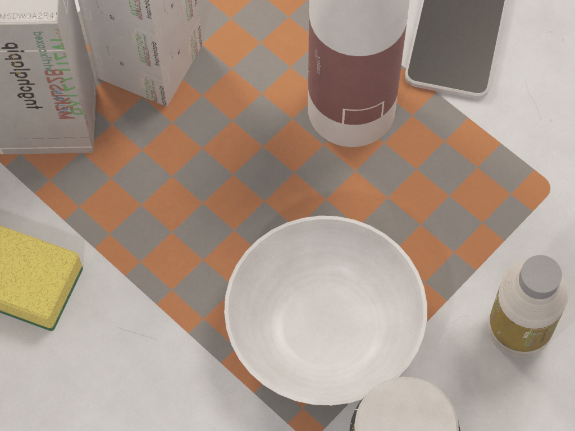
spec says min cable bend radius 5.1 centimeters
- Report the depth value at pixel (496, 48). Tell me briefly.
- Looks like 126.7 centimeters.
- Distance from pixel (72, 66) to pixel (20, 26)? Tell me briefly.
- Roughly 7.7 centimeters.
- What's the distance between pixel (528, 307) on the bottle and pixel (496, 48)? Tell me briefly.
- Looks like 28.7 centimeters.
